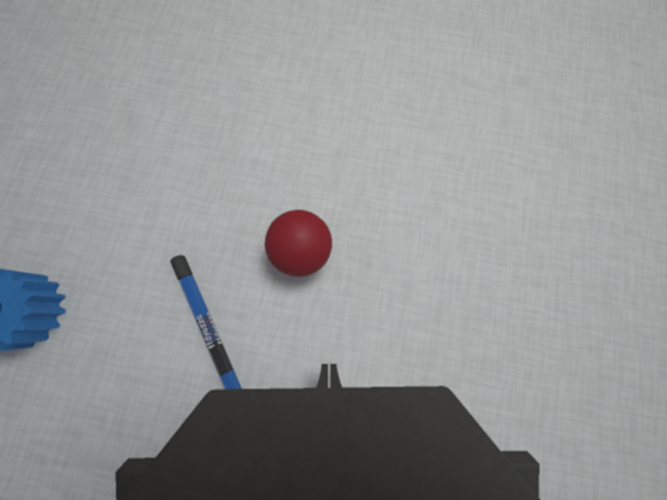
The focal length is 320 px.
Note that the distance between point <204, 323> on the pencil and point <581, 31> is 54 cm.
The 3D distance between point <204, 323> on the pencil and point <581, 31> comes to 54 cm.
